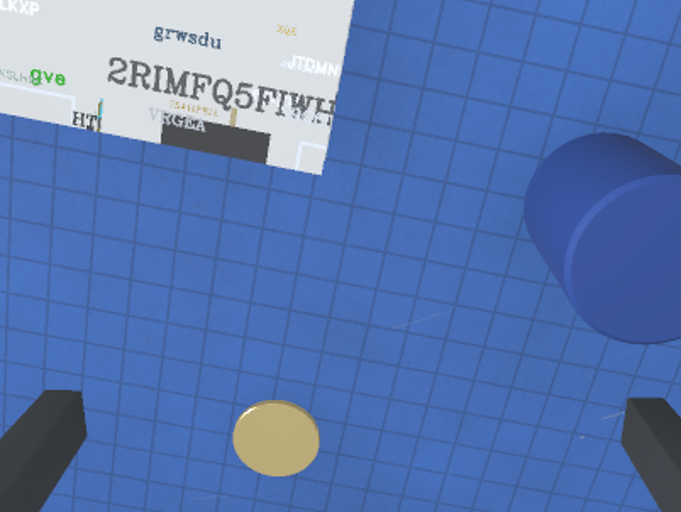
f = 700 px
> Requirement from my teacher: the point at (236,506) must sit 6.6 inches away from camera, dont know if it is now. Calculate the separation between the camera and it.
6.9 inches.
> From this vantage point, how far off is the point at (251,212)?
5.8 inches.
